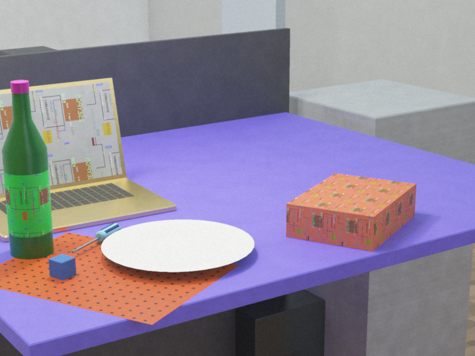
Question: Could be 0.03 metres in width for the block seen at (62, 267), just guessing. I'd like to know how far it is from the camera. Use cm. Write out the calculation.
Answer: Actual size ≈ 4.2 cm
Edges: (49, 268), (75, 266)
Size in the image = sqrt((75 - 49)^2 + (268 - 266)^2) = 26 px
Focal length ≈ 950 px
Depth = focal length * actual size / size in the image = 950 * 4.2 / 26 = 153.5 cm
